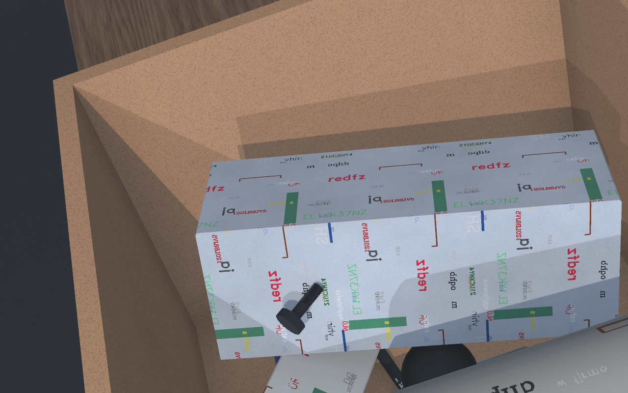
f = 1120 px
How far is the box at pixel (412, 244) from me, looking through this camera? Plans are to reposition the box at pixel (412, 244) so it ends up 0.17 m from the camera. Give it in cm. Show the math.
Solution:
Actual size: about 20.1 cm
Edge pixels: (201, 265), (620, 229)
Size in the image = sqrt((620 - 201)^2 + (265 - 229)^2) = 421 px
Distance from the camera = focal length * actual size / size in the image = 1120 * 20.1 / 421 = 53.5 cm
